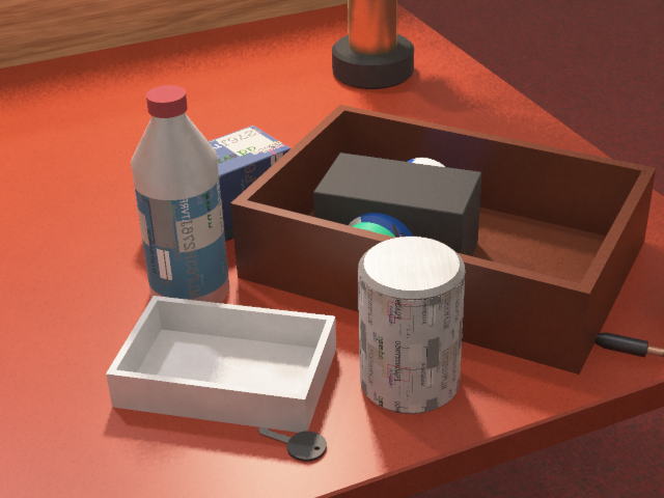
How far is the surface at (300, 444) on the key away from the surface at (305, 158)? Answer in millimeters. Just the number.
309
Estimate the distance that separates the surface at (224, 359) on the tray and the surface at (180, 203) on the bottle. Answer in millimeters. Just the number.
125
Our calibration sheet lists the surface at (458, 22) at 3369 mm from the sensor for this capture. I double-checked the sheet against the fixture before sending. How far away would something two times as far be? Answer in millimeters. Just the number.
6738
